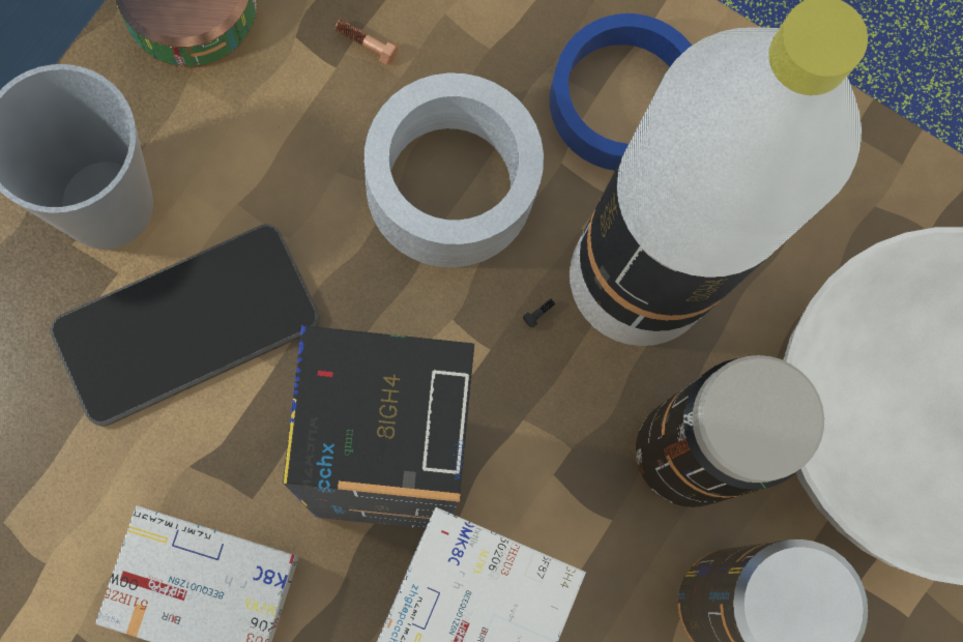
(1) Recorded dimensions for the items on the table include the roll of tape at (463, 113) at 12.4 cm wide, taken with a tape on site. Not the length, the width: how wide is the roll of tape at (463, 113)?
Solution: 12.4 cm
